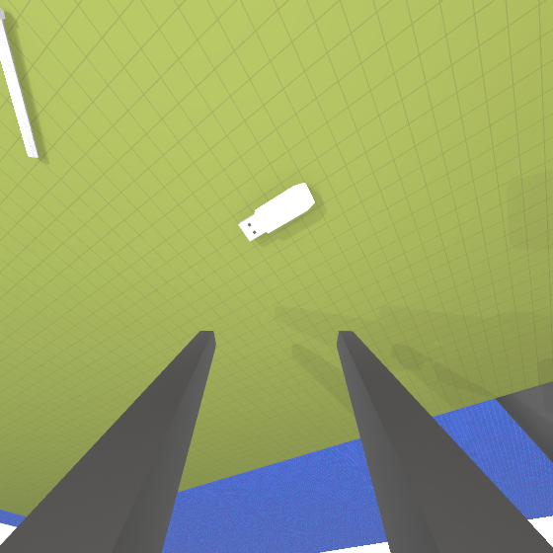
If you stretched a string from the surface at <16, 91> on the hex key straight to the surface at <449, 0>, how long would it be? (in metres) 0.192
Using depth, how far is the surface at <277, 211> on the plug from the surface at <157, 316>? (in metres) 0.123
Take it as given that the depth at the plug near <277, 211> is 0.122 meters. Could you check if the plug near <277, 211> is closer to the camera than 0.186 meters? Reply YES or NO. YES
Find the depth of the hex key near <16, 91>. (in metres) 0.1
